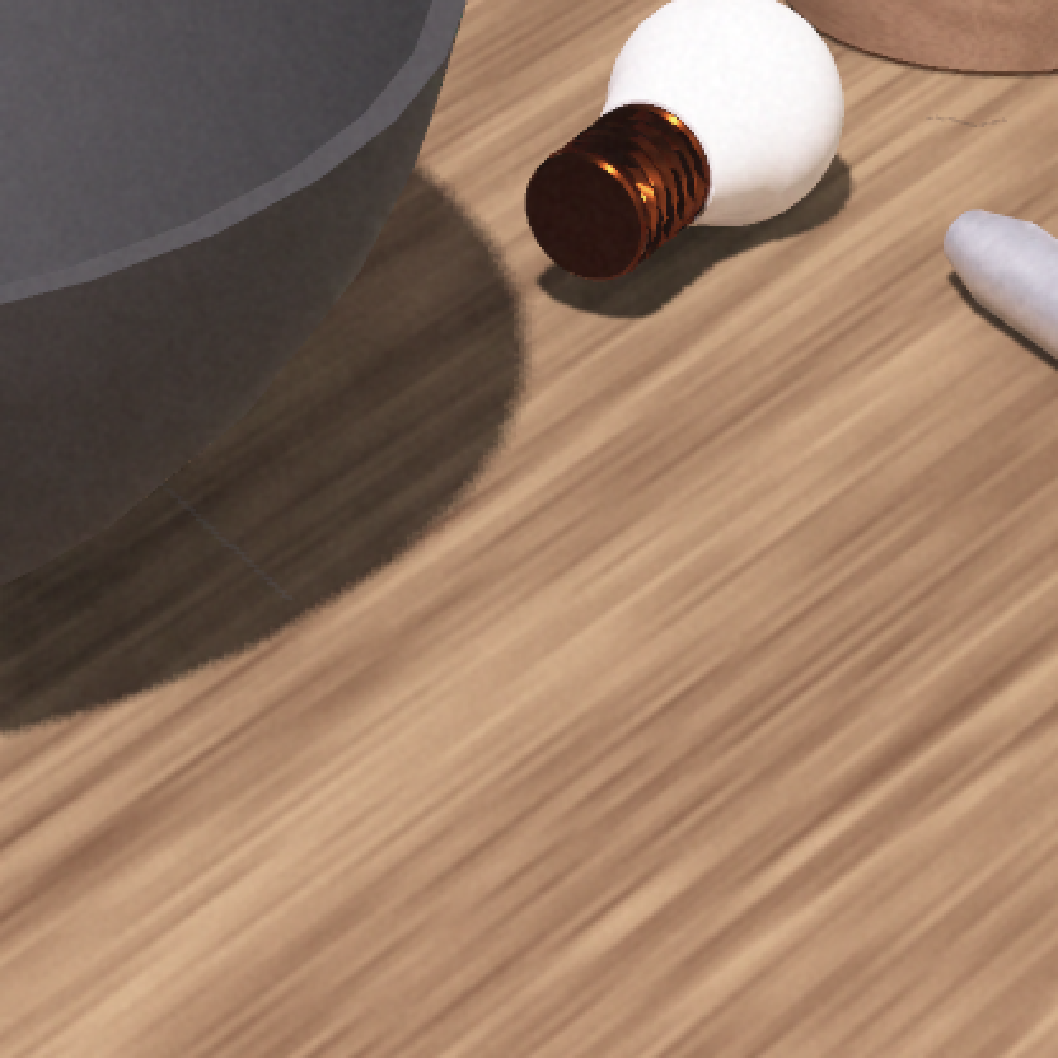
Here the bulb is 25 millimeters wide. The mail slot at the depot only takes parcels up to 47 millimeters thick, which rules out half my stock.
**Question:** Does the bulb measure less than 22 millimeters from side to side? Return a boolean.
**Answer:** false

